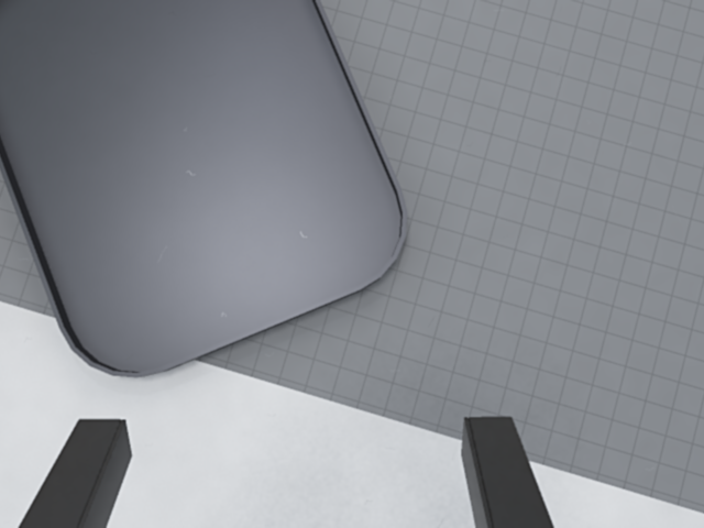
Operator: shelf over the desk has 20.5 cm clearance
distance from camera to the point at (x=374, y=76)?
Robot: Roughly 37.2 cm.
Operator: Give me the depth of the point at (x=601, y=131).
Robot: Roughly 37.1 cm.
